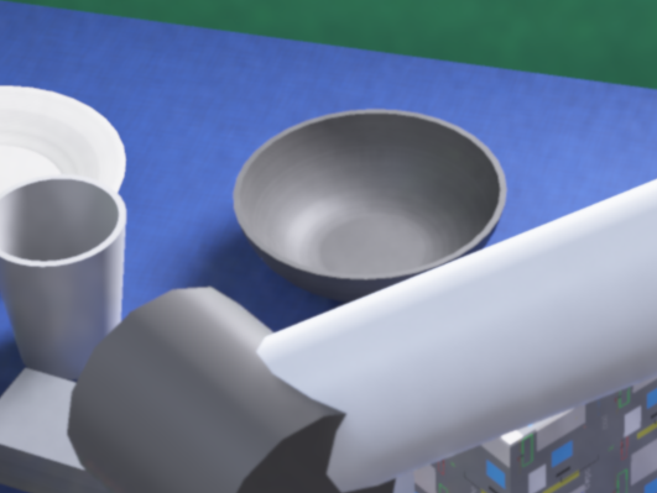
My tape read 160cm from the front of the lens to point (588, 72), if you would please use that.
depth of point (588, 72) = 160cm.
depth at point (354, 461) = 82cm.
